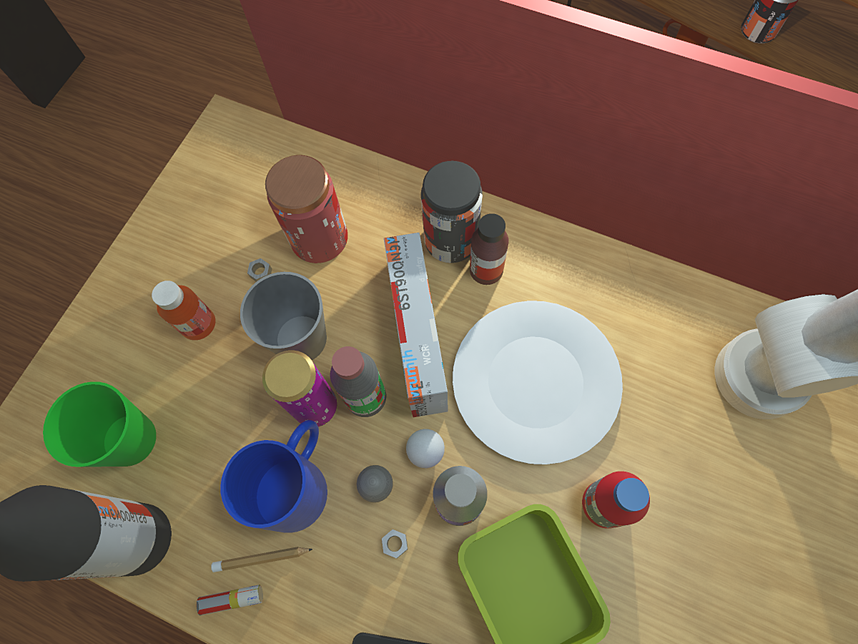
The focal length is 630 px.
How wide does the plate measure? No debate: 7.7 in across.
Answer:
7.7 in.
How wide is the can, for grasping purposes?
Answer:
1.9 in.
